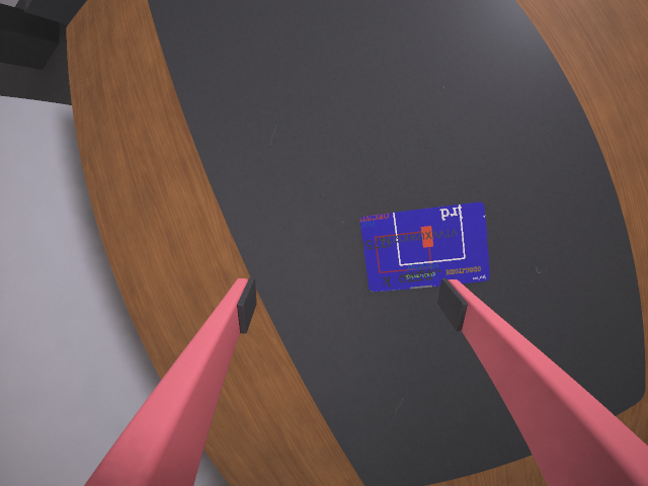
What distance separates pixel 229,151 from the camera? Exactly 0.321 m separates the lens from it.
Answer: 0.321 m
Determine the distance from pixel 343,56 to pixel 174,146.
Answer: roughly 0.219 m
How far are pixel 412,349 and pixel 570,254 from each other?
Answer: roughly 0.178 m
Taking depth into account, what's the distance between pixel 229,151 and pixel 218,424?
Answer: roughly 0.366 m
